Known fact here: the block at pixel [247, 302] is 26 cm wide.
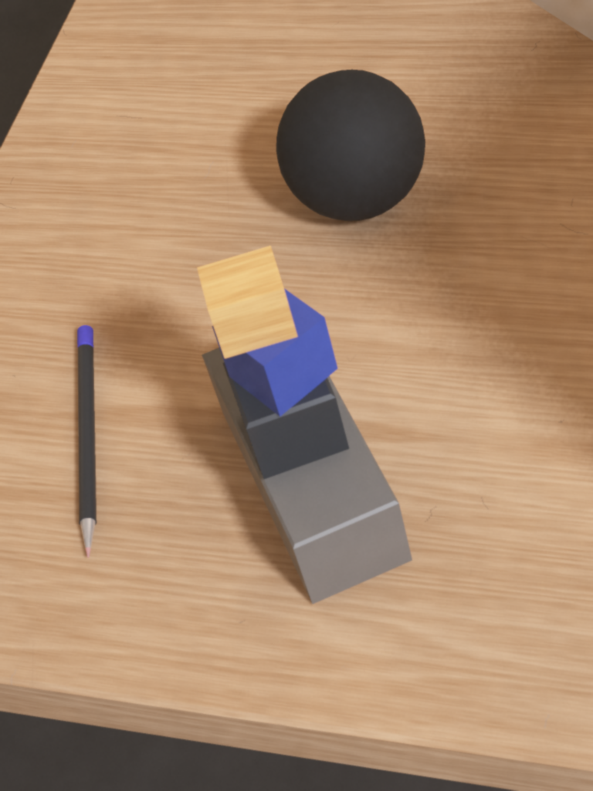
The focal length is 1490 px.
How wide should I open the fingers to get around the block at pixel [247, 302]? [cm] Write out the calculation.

26 cm can't be right, so I'll go by the picture.
Depth ≈ 49.2 cm
Edges: (209, 313), (284, 291)
Apparent size = √((284 - 209)² + (313 - 291)²) = 78 px
Actual size = depth · apparent size / focal length = 49.2 · 78 / 1490 = 2.6 cm
